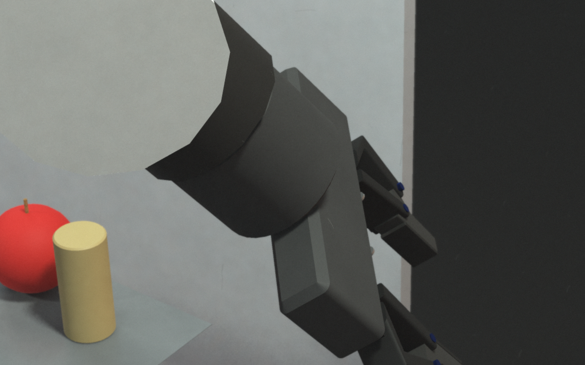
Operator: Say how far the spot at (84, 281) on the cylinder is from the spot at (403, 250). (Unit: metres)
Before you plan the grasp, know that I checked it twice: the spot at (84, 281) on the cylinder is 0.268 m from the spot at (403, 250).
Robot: It's 0.268 m, as stated.
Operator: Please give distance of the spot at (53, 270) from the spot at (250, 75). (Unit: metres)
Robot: It comes to 0.432 m.
